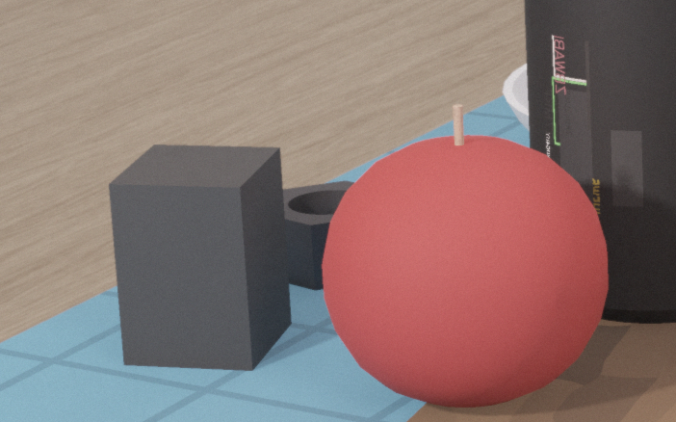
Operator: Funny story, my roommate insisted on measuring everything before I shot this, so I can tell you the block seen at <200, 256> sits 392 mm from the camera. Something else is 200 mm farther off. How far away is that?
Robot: 592 mm.
